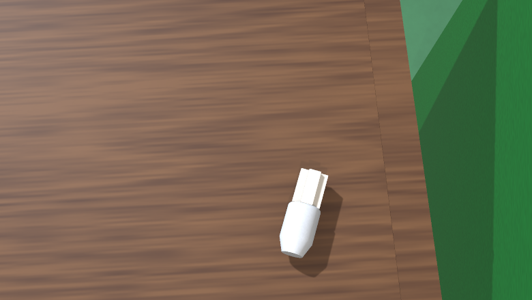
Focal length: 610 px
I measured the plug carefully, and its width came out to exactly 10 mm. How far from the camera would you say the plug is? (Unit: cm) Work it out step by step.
Physical span = 1.0 cm (given)
Edge pixels: (287, 208), (318, 217)
Span in pixels = √((318 - 287)² + (217 - 208)²) = 32 px
Distance = focal length · physical span / span in pixels = 610 · 1.0 / 32 = 19.1 cm
